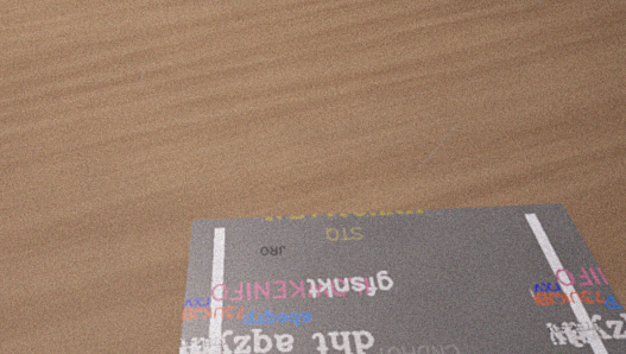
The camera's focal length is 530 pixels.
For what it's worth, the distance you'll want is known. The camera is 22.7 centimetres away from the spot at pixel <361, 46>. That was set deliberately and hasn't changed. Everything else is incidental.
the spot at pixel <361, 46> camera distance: 22.7 centimetres
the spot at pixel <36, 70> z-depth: 21.2 centimetres
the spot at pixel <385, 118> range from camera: 19.3 centimetres
